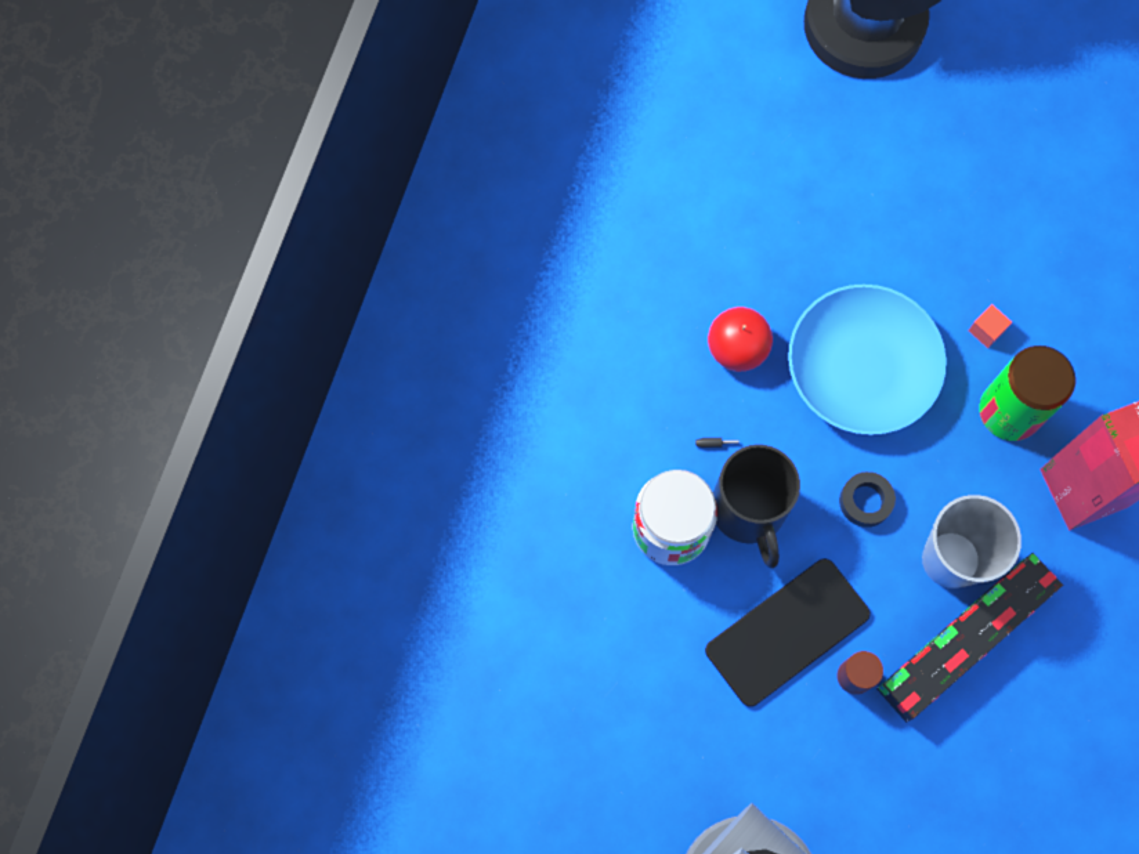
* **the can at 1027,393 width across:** 0.06 metres
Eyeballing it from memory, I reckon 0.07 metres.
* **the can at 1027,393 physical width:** 0.06 metres
